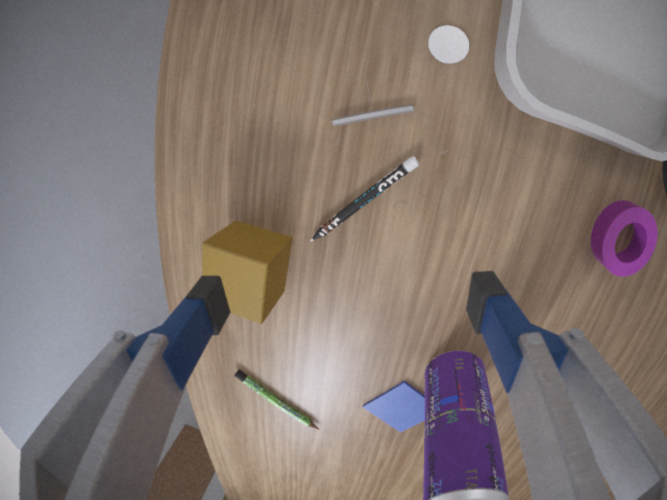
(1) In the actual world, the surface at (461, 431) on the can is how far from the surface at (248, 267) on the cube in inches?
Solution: About 6.7 inches.
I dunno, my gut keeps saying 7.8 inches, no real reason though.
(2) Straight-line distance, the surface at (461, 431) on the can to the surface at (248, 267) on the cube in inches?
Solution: About 6.7 inches.
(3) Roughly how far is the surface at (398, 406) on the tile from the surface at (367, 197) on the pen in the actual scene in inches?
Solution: About 8 inches.
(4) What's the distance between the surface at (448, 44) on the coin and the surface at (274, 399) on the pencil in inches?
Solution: About 13.6 inches.
